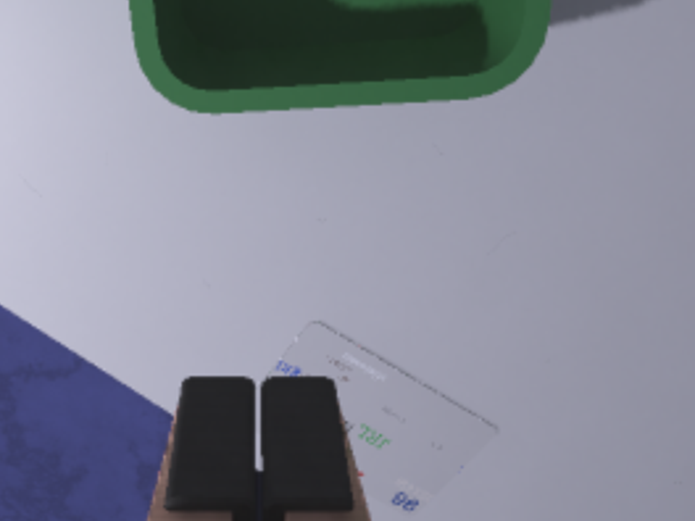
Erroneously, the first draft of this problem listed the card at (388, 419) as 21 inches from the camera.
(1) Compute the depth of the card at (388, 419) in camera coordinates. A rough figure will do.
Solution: About 12 inches.
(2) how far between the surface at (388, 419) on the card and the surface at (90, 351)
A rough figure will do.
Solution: About 5 inches.
